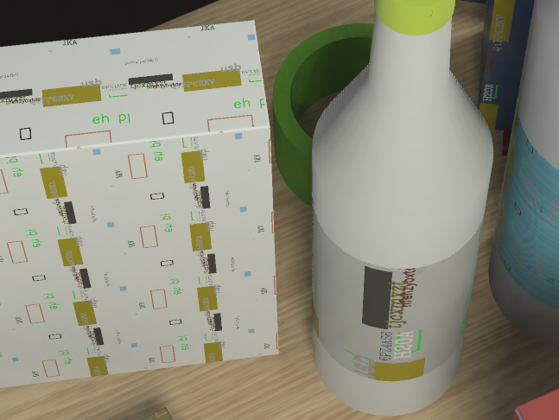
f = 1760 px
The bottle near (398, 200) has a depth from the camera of 71cm.
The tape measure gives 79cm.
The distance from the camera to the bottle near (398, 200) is 79cm.
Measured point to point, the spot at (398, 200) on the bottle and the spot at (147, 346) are 23cm apart.
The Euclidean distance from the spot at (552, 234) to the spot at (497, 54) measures 15cm.
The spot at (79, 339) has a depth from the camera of 95cm.
